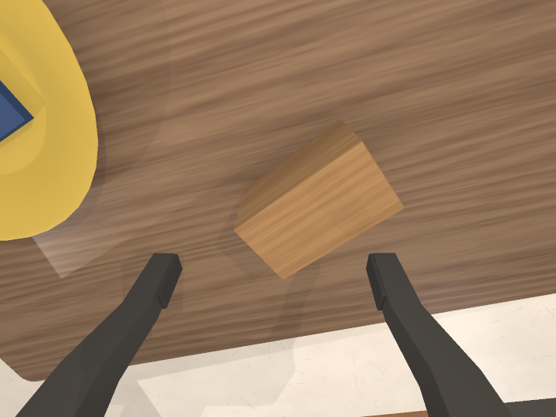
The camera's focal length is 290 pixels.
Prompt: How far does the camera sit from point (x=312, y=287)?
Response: I'd say 214 mm.

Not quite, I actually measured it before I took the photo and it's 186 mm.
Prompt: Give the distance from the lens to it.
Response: The stated value is 186 mm.

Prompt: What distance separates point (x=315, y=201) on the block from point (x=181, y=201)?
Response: It comes to 82 mm.

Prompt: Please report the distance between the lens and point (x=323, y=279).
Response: The depth is 183 mm.

